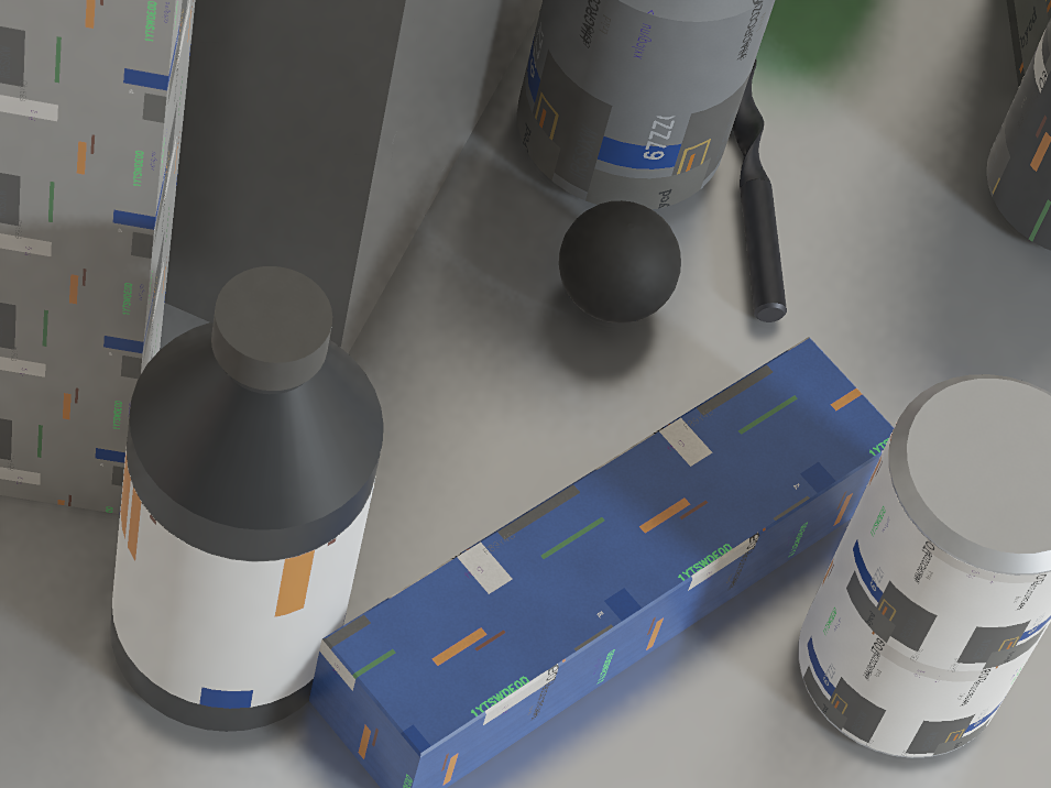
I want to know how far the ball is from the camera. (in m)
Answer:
0.999
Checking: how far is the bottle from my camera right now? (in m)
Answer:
0.823
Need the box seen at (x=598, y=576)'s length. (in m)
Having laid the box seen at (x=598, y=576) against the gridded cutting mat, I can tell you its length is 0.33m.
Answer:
0.33
